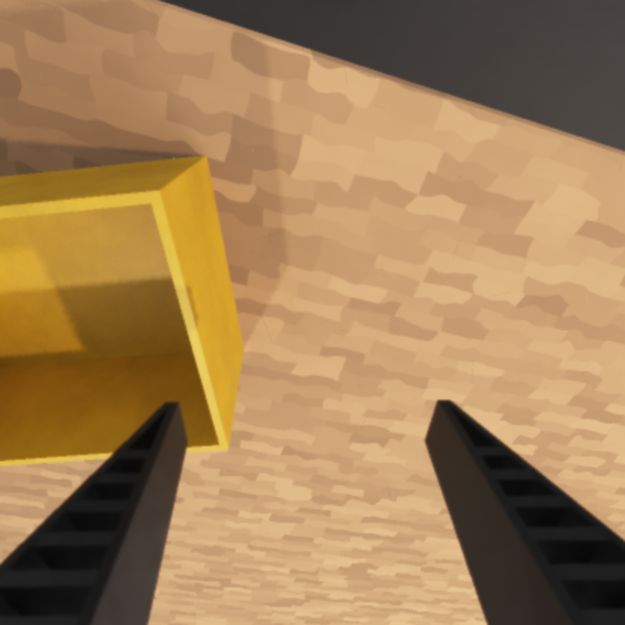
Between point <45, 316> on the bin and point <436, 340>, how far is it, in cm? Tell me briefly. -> Around 27.5 cm, point to point.
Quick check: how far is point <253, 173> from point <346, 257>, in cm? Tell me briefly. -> Close to 7.6 cm.
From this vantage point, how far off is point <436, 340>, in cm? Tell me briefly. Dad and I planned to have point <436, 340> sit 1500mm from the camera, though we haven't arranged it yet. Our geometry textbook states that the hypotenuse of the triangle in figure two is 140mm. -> 26.7 cm, roughly.
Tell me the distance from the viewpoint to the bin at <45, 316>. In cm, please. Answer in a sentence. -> Its depth is about 22.6 cm.
